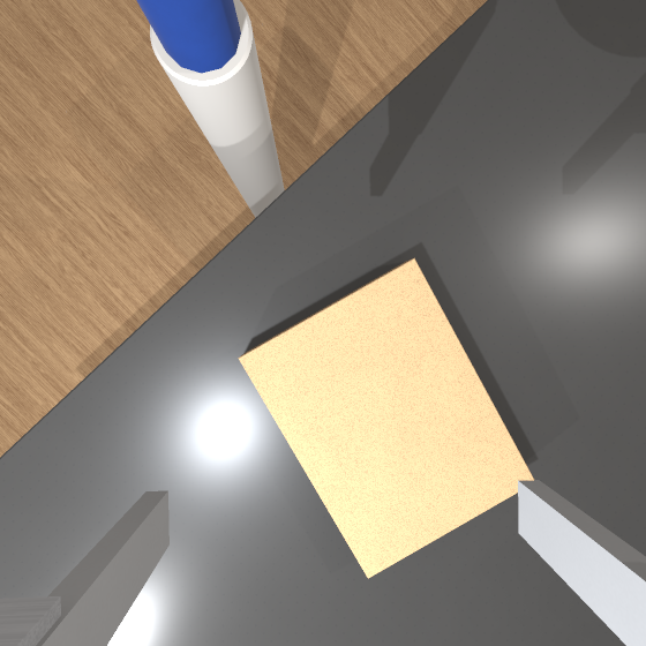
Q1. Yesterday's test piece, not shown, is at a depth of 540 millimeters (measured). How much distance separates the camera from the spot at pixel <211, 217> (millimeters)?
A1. 1112 millimeters.

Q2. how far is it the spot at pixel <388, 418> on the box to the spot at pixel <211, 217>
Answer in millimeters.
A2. 929 millimeters.

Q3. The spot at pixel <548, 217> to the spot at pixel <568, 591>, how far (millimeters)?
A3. 387 millimeters.

